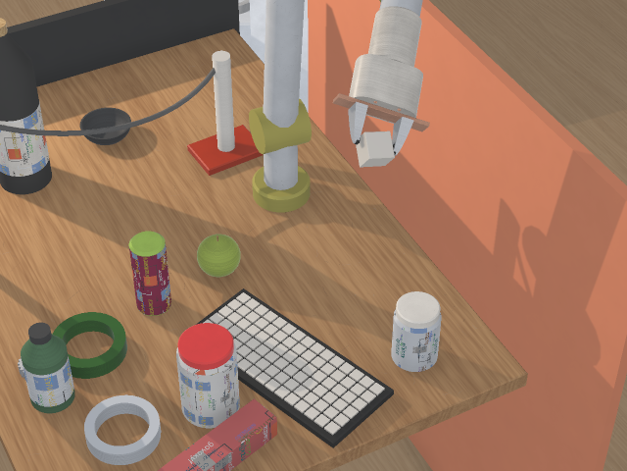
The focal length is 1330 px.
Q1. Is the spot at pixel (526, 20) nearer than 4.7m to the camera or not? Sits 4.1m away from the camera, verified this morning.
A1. Yes

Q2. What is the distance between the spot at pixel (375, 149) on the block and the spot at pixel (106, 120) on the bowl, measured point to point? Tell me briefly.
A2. 0.77m

